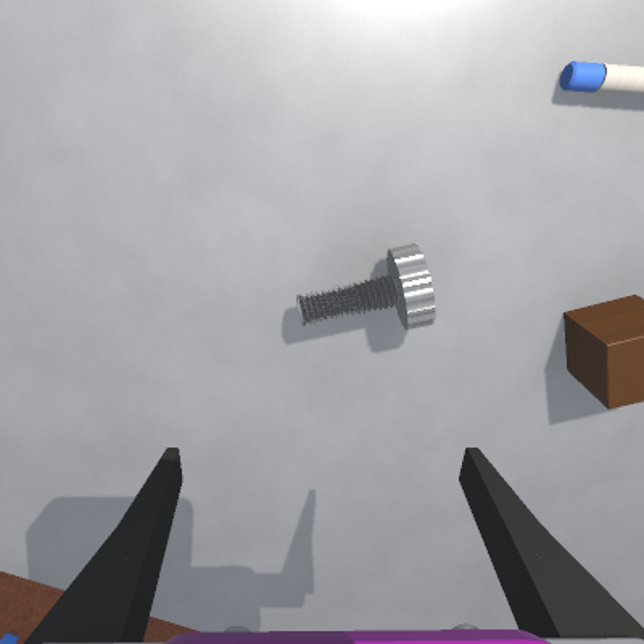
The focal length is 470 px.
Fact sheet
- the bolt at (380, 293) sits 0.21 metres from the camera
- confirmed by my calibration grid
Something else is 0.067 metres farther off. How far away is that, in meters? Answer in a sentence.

That would be 0.277 metres.

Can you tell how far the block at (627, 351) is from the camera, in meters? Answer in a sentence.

The camera is separated from the block at (627, 351) by 0.217 metres.

